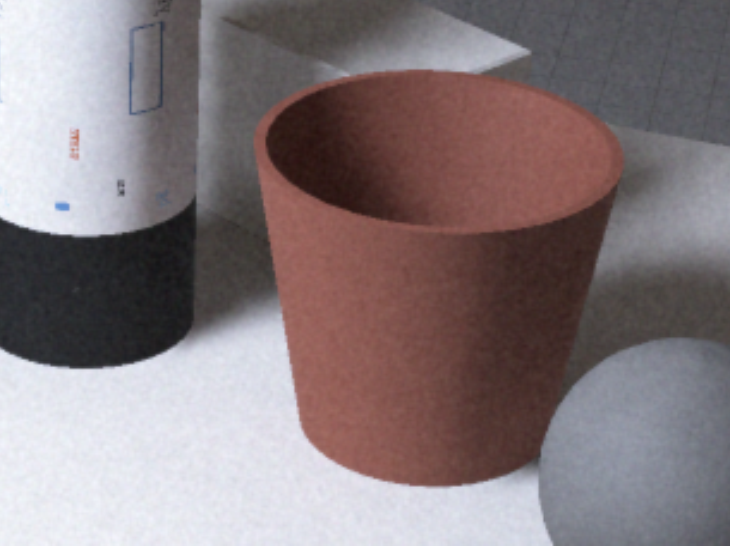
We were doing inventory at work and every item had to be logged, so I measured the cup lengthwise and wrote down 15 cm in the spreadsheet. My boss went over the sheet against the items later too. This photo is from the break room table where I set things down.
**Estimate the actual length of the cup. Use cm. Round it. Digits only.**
15

